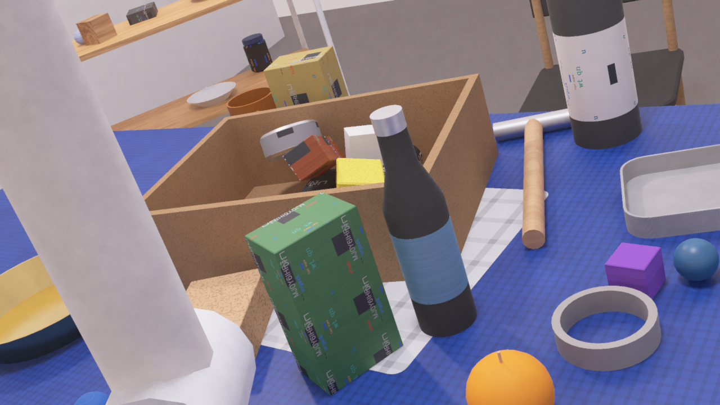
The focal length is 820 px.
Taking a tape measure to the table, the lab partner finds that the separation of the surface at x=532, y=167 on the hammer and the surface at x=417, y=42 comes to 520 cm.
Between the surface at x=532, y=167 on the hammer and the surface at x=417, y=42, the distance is 520 cm.
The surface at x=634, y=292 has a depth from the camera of 93.7 cm.
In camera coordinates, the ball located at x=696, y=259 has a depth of 94.2 cm.
